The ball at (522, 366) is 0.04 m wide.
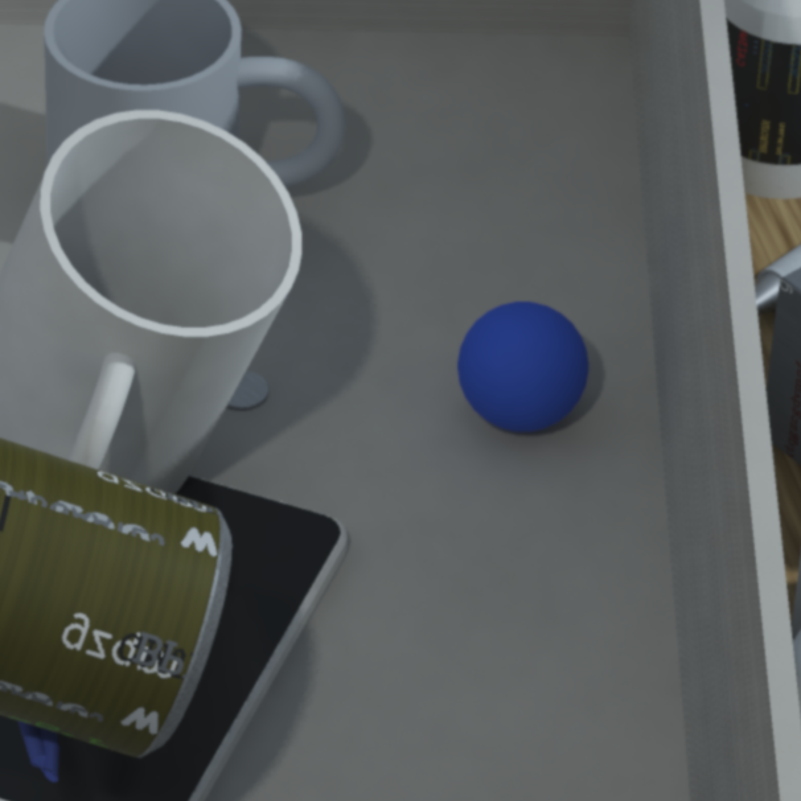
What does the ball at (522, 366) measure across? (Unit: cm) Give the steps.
Real span = 4.0 cm (given)
No estimate is needed, so the answer is 4.0 cm.
